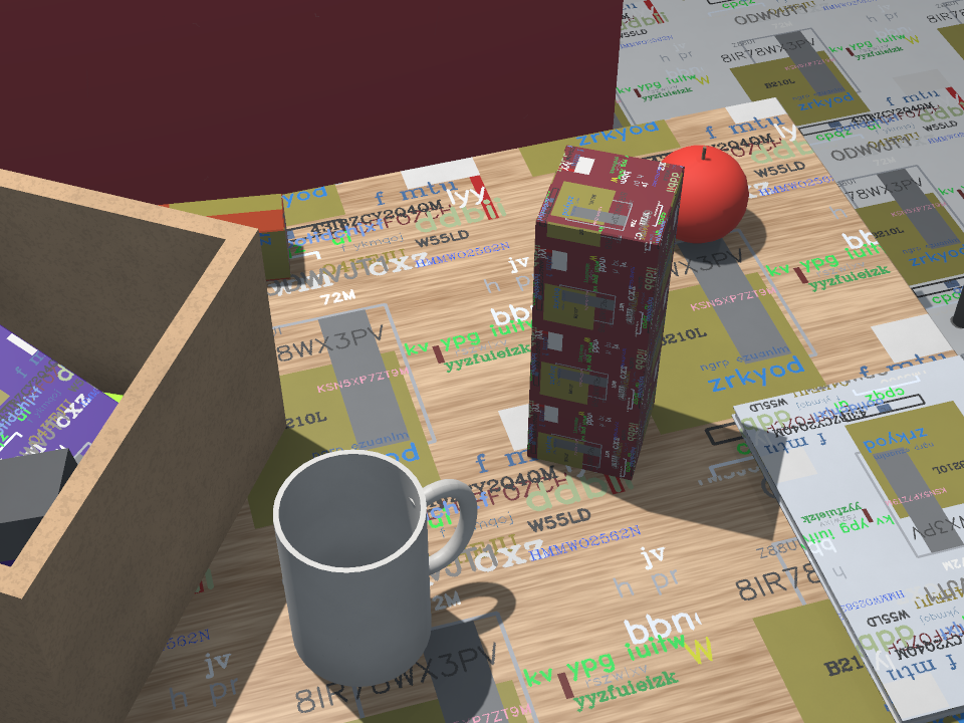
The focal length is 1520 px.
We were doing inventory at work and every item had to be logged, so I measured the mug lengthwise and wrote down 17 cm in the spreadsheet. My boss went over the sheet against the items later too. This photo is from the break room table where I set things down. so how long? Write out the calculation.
Actual span = 17.0 cm (from the question)
There's nothing to calculate: the length is 17.0 cm.
